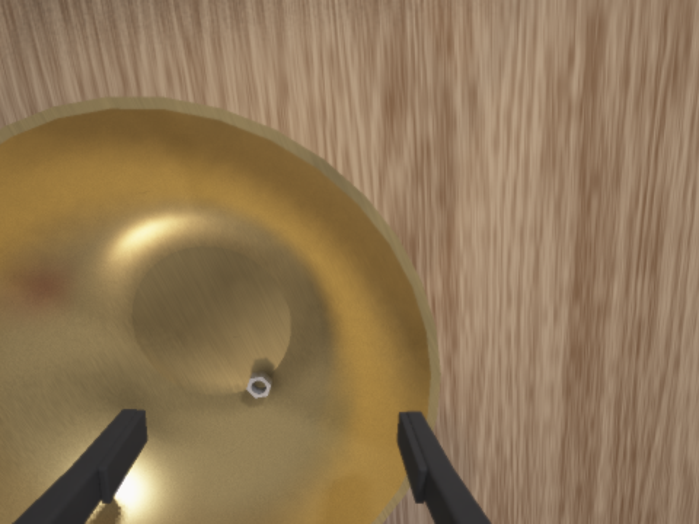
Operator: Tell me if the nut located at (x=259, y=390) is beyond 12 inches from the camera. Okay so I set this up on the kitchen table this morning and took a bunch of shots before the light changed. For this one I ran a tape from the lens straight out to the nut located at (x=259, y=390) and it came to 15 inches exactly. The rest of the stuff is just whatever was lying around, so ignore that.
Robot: yes
